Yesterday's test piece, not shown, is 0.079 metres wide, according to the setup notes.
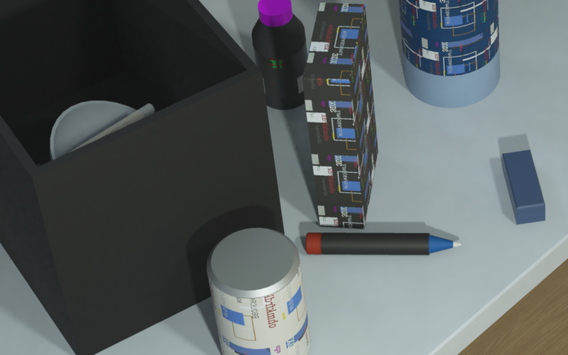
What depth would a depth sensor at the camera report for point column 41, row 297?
approximately 1.8 metres
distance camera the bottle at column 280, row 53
approximately 1.9 metres
